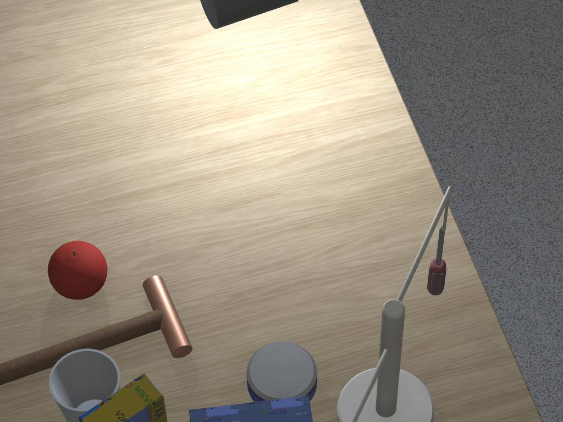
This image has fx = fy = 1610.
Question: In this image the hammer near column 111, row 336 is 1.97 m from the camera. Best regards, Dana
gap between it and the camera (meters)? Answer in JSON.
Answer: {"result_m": 1.97}

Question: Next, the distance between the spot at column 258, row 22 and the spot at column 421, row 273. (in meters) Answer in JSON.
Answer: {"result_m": 0.48}

